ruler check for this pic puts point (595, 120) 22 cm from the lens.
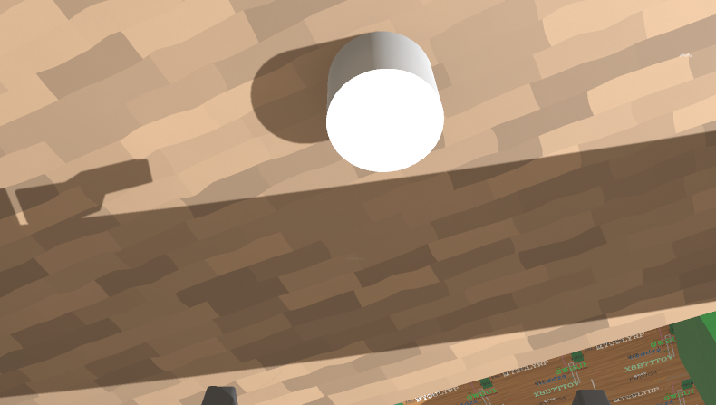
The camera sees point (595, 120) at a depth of 22 cm.
